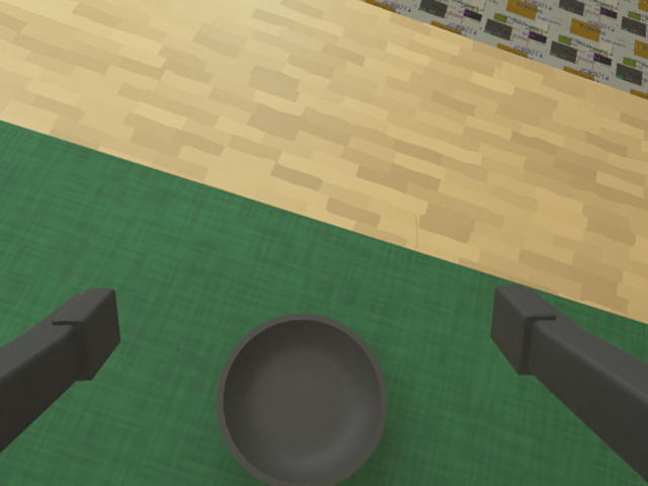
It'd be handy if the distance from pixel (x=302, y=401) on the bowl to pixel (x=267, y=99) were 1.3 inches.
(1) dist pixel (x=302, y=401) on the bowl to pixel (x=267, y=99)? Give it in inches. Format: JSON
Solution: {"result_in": 7}
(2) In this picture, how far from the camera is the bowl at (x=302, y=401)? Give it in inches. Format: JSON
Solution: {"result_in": 9.7}
